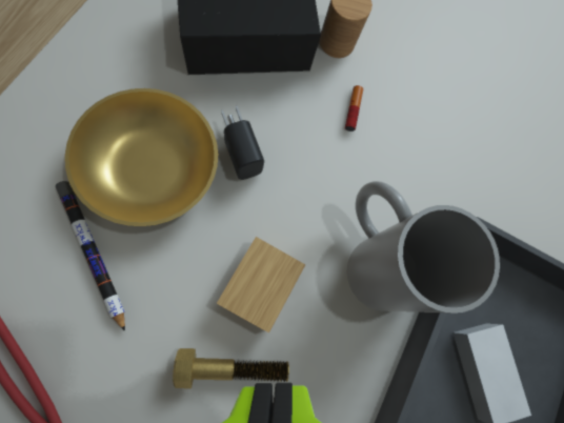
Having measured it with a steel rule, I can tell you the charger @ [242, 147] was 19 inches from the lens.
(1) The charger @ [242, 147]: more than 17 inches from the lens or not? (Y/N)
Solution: Y
